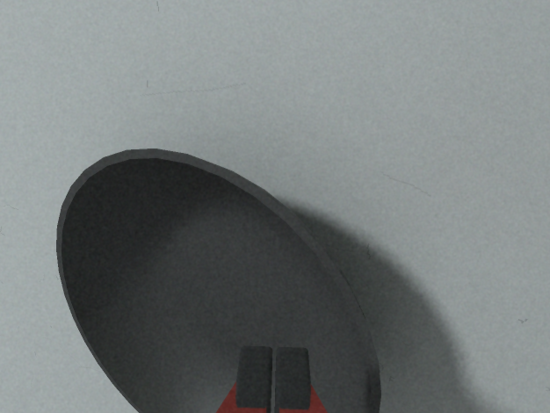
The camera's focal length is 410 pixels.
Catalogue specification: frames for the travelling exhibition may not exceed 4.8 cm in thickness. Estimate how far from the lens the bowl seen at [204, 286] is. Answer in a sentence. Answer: That's 17.5 cm.
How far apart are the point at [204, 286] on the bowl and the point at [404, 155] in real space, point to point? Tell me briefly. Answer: Looks like 10 cm.
